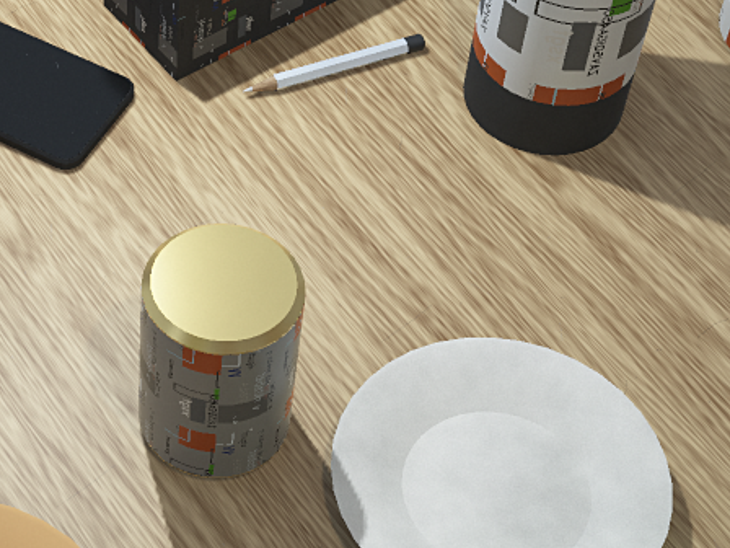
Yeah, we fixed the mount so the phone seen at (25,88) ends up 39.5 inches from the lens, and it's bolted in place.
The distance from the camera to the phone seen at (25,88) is 39.5 inches.
